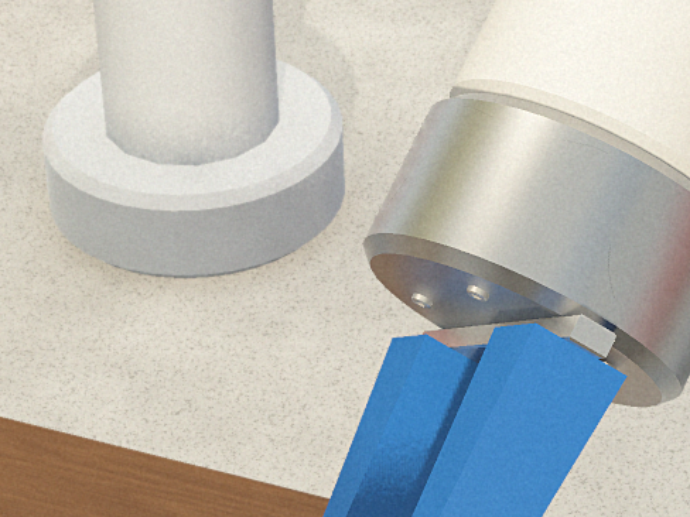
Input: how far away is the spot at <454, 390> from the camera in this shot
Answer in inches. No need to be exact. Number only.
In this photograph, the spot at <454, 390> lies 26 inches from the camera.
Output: 26
